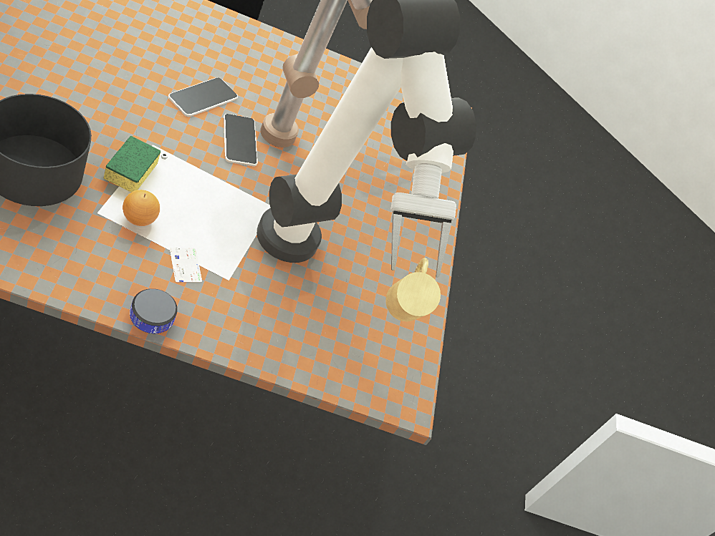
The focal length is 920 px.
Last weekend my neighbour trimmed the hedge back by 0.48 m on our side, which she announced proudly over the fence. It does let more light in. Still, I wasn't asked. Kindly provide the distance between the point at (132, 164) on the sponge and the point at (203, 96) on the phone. 0.33 m
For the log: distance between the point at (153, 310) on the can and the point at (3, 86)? 0.66 m
